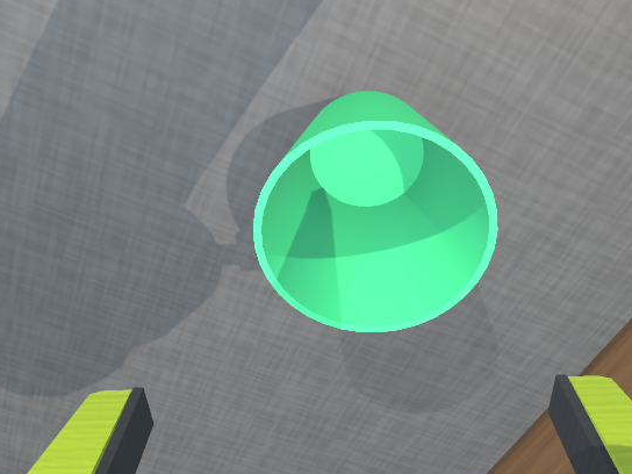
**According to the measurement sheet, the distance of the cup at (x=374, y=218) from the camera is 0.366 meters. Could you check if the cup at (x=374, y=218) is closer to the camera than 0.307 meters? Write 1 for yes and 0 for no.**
0

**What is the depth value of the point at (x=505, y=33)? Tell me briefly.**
That's 0.321 meters.

